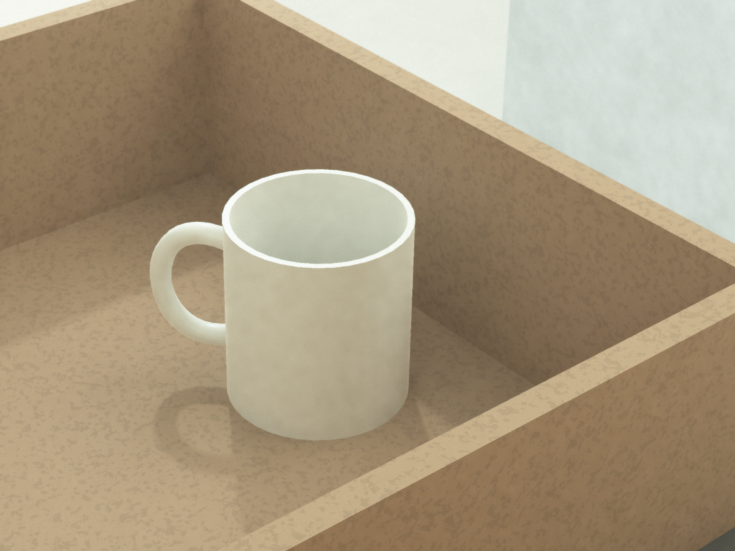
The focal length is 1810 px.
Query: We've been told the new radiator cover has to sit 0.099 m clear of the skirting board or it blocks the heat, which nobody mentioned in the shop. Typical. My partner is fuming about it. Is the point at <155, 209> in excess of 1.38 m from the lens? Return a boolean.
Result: false
